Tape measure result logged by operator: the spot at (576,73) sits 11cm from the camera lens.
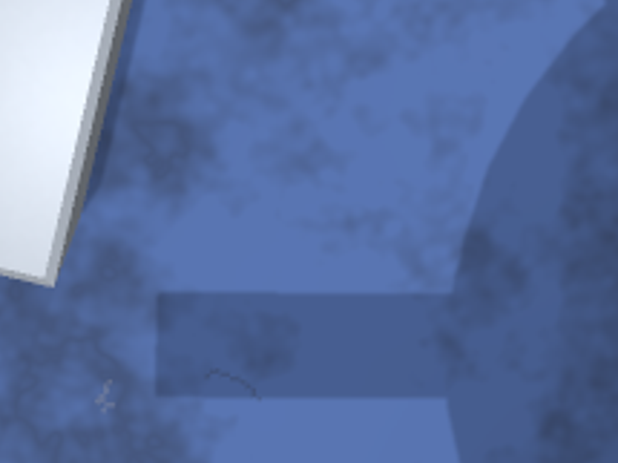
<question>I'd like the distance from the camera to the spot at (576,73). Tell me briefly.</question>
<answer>The depth is 11cm.</answer>
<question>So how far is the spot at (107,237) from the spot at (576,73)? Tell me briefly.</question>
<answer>4.8cm</answer>
